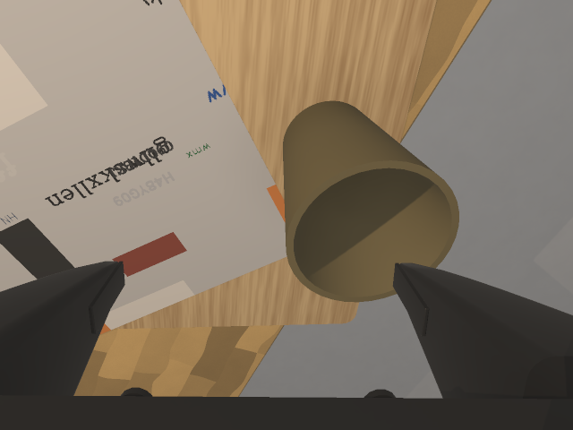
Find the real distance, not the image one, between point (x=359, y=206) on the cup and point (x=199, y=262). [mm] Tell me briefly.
Looks like 106 mm.

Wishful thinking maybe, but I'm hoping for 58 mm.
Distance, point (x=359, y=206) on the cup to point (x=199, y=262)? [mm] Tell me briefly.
About 106 mm apart.

